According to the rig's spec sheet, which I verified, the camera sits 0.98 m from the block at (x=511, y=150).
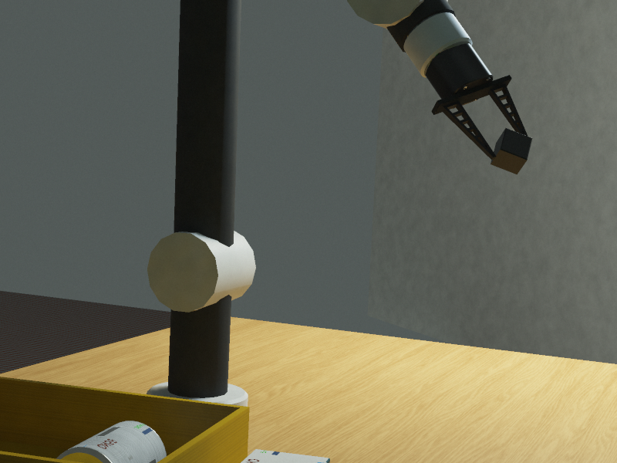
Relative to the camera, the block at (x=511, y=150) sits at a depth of 0.98 m.
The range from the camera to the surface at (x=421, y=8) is 1.02 m.
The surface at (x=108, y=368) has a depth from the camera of 1.35 m.
